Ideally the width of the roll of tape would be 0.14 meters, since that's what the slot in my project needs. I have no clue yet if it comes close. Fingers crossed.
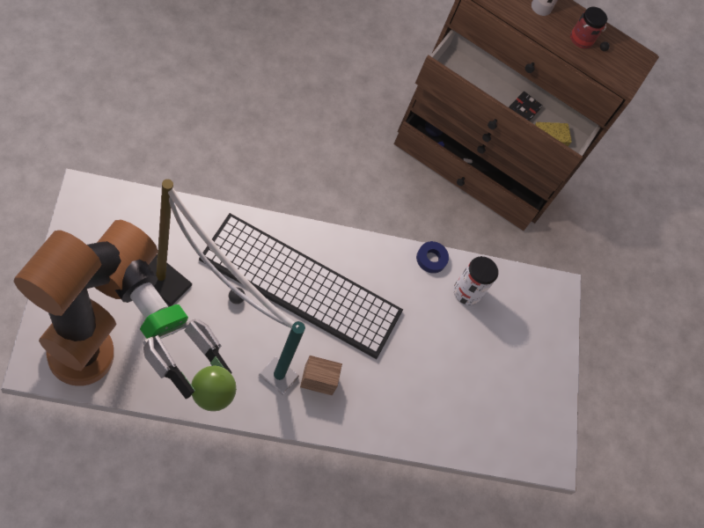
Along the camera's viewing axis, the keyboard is 2.16 meters out.
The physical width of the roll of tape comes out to 0.07 meters.
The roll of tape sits 2.24 meters from the camera.
